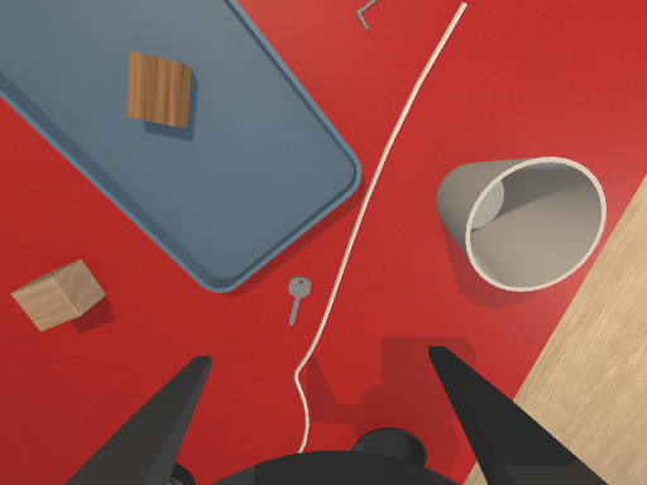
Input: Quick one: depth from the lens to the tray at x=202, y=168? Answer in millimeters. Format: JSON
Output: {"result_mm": 295}
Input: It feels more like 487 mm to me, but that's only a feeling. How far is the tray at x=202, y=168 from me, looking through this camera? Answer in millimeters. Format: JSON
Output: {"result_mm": 295}
